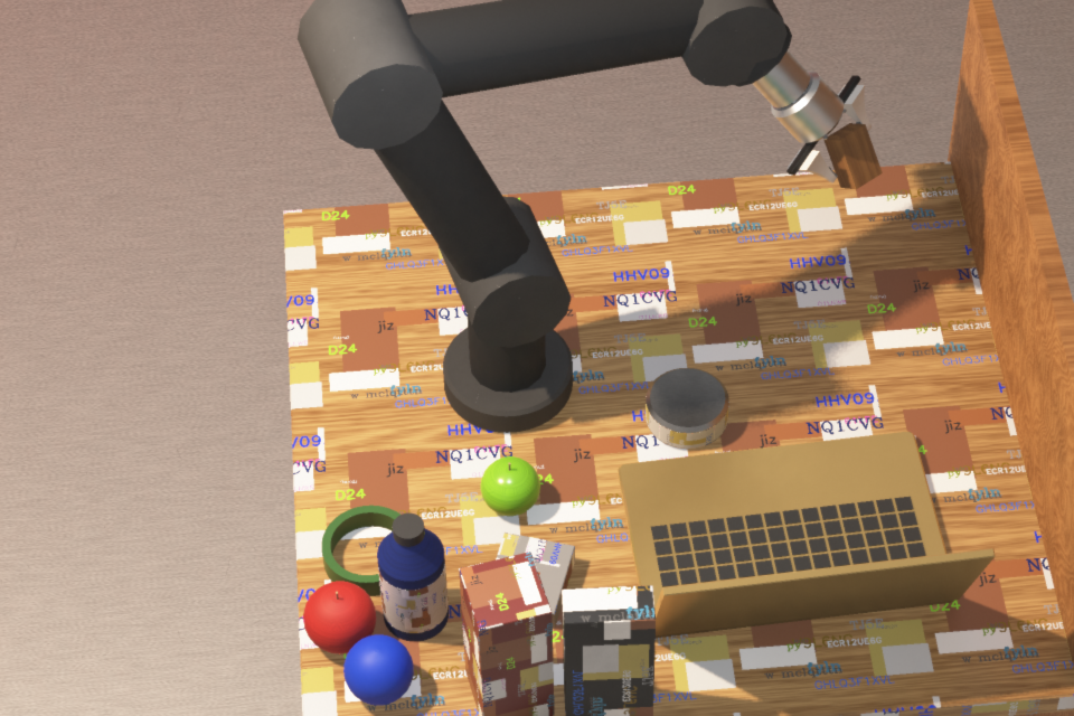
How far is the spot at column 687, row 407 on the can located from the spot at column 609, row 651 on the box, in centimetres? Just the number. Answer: 37
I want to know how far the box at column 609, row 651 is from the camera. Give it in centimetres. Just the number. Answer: 259
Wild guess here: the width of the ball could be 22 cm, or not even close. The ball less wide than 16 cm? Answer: yes
